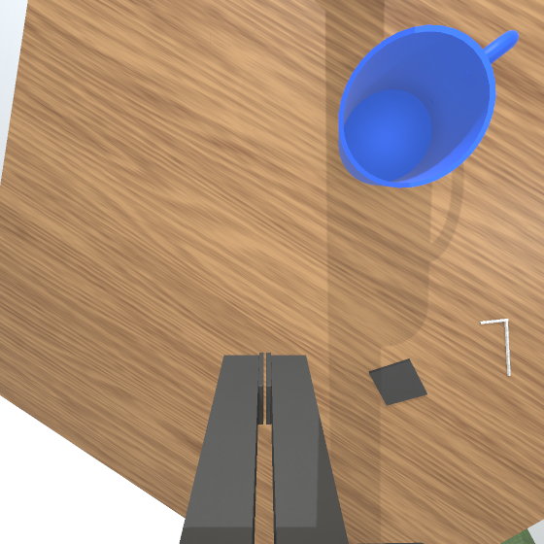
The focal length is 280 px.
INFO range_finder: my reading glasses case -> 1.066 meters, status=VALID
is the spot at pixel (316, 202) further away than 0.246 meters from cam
yes
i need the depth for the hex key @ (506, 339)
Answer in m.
about 0.304 meters
